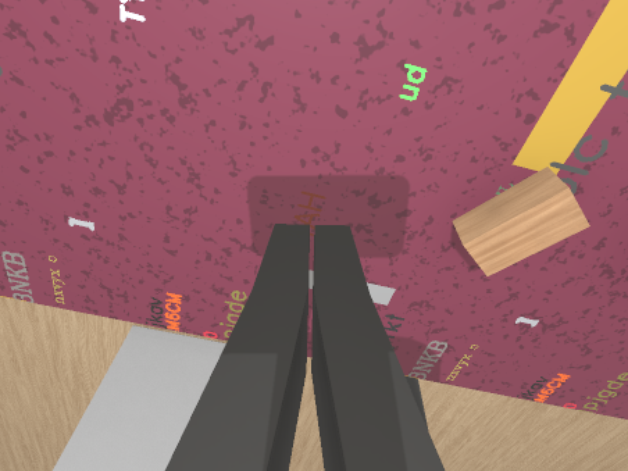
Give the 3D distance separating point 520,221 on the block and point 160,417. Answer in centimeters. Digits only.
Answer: 156.6
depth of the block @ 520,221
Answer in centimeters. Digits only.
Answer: 19.3
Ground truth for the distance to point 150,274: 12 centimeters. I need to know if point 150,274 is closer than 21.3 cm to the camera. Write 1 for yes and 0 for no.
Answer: 1
